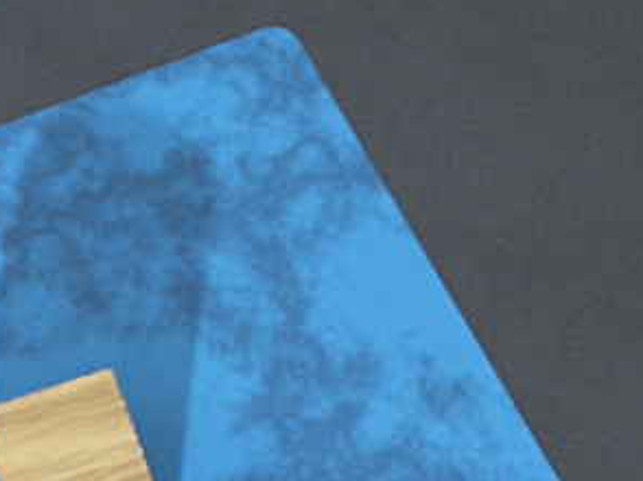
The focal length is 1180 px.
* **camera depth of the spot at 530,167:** 50cm
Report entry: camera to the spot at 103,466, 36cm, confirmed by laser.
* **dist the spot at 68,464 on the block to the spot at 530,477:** 17cm
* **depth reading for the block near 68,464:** 36cm
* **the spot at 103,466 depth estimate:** 36cm
